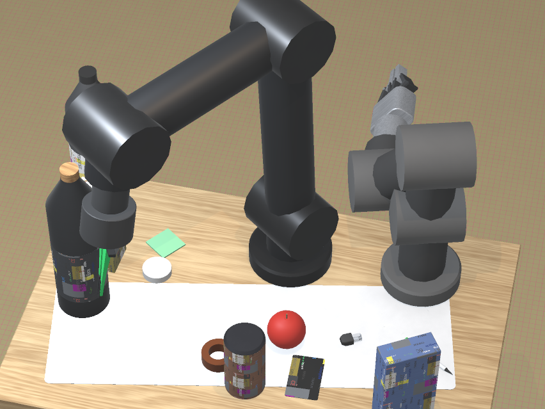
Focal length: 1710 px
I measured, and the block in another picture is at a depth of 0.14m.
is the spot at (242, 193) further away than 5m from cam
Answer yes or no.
no
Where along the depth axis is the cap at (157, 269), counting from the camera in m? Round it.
about 2.9m
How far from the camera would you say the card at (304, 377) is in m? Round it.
about 2.8m
